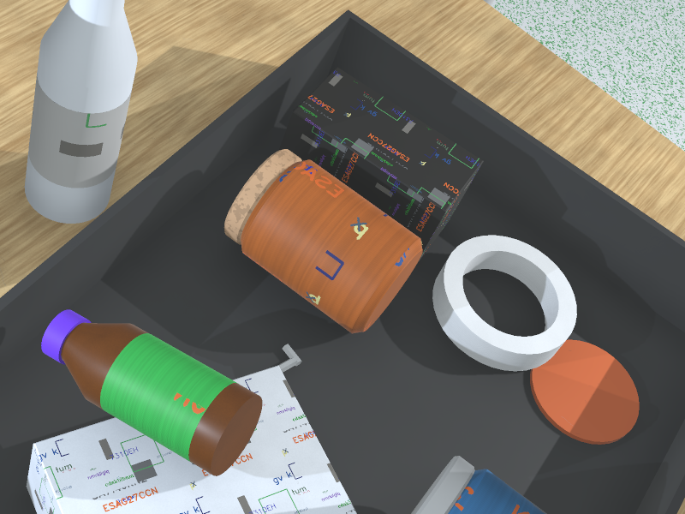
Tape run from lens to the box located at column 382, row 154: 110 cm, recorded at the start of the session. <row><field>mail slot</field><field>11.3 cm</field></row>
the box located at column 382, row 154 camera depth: 110 cm
